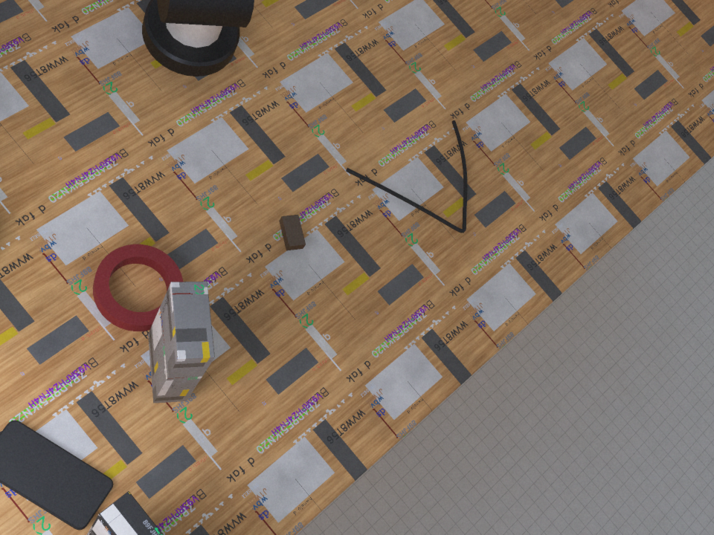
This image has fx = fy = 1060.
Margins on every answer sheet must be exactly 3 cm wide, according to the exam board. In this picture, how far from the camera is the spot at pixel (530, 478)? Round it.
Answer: The camera sees the spot at pixel (530, 478) at a depth of 229 cm.
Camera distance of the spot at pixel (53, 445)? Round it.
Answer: In camera coordinates, the spot at pixel (53, 445) has a depth of 127 cm.
